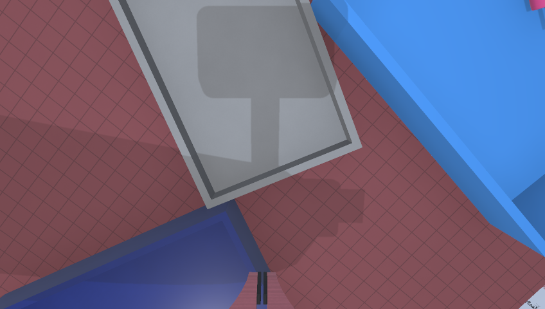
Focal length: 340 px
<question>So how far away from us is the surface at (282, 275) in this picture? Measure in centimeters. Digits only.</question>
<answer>28.5</answer>
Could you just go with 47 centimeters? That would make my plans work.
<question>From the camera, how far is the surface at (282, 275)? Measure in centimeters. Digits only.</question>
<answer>28.5</answer>
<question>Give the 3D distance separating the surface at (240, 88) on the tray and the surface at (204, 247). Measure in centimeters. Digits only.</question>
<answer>13.2</answer>
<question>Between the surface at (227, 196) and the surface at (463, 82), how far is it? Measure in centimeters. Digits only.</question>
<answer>19.7</answer>
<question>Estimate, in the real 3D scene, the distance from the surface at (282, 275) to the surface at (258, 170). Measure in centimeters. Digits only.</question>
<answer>9.5</answer>
